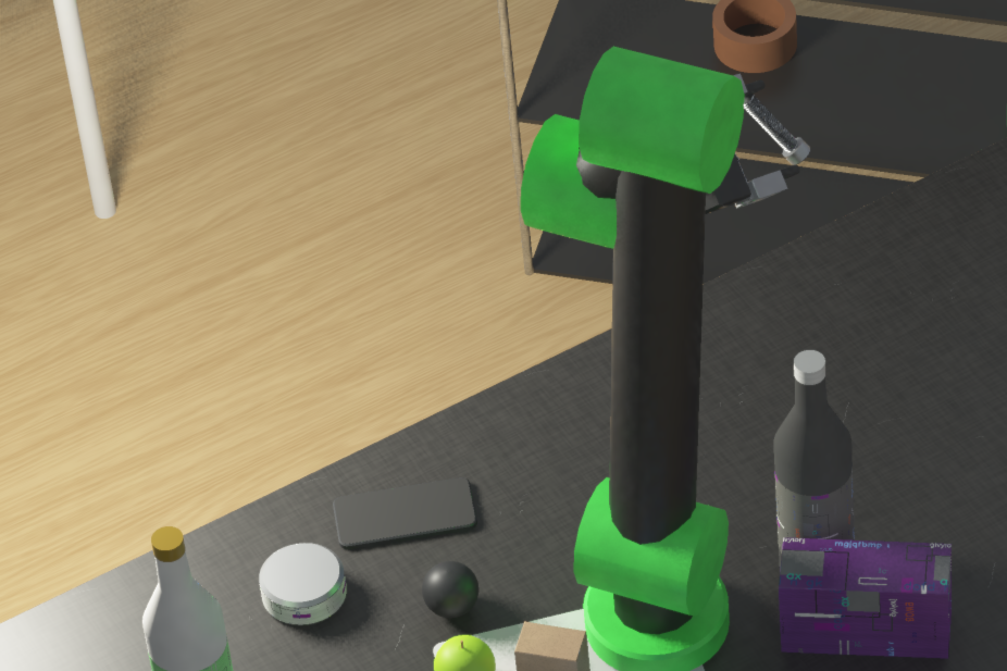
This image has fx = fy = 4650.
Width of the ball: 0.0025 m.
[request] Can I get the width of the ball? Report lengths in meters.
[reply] Roughly 0.05 m. The 0.0025 m figure must have the wrong number or unit.
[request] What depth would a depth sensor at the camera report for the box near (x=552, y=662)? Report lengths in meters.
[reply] 4.51 m
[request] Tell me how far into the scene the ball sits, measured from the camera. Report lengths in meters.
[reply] 4.59 m
